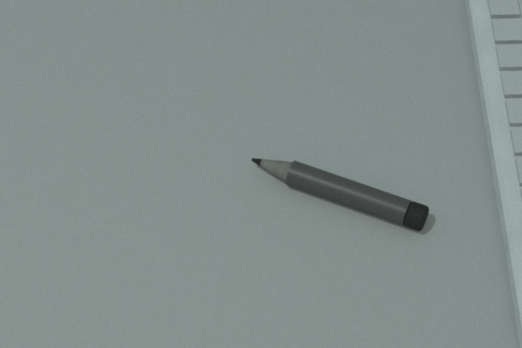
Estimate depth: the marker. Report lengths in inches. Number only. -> 23
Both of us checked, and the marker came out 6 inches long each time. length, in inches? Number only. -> 6
